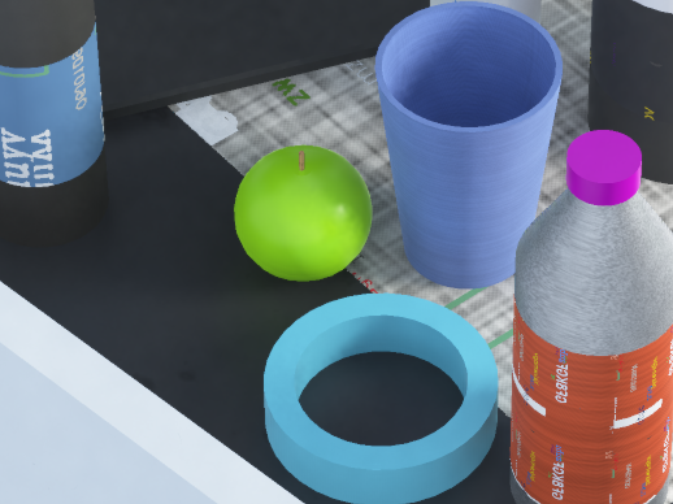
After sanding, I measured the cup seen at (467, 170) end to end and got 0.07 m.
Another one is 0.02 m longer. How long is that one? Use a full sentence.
It works out to 0.09 m.

